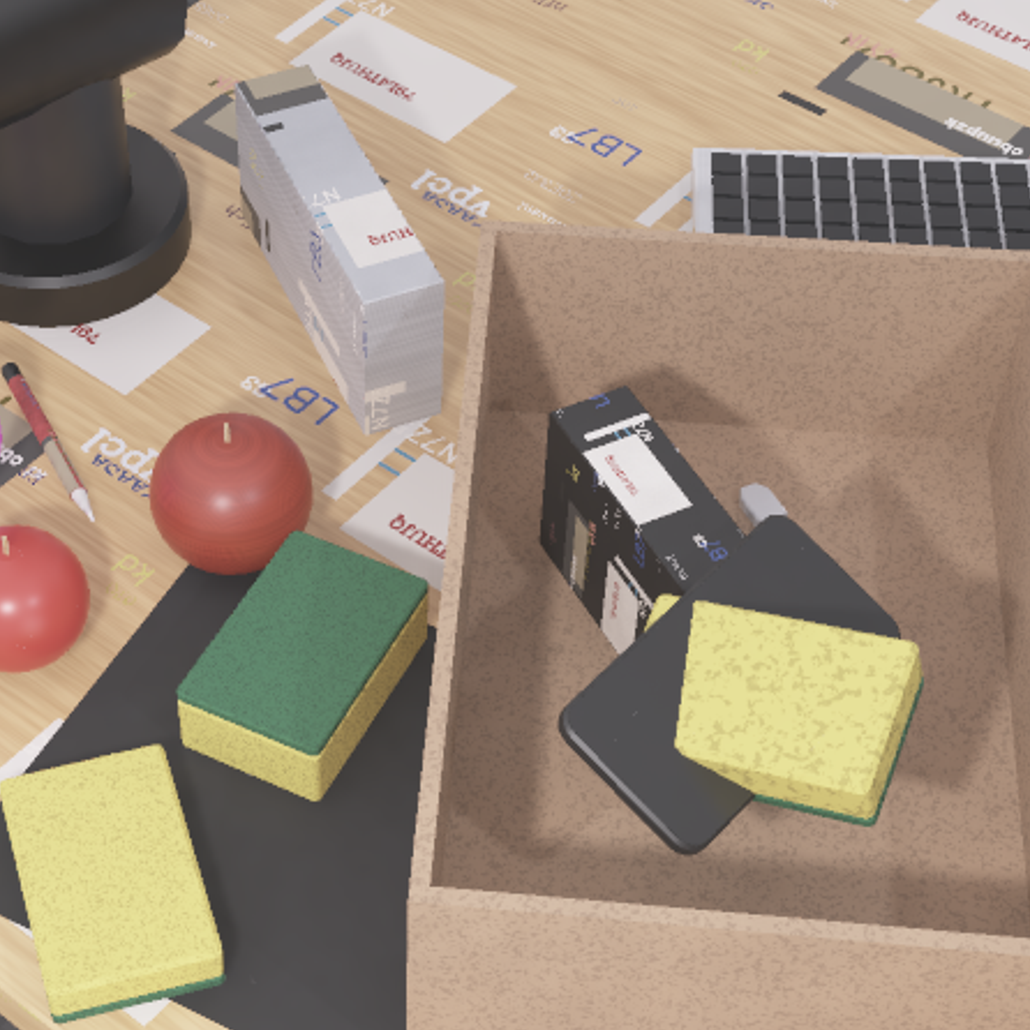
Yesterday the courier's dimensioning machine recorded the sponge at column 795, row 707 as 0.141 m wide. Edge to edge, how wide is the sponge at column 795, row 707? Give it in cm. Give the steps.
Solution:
True size: about 14.1 cm (given)
So the width is 14.1 cm.
